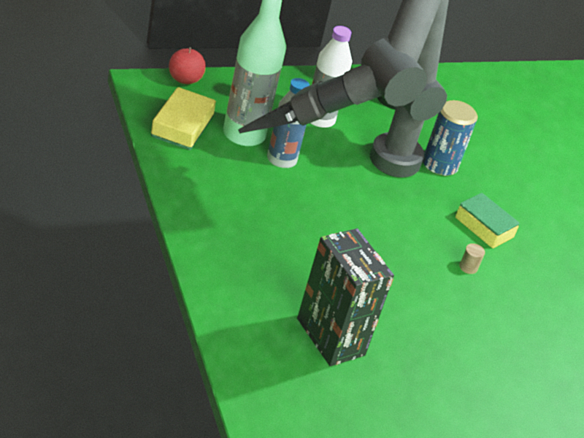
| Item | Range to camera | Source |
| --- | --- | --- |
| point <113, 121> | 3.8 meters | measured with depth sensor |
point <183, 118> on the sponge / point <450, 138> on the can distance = 0.53 meters
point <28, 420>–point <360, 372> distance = 1.29 meters
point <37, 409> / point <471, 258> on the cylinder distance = 1.34 meters
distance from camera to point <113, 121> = 3.8 meters
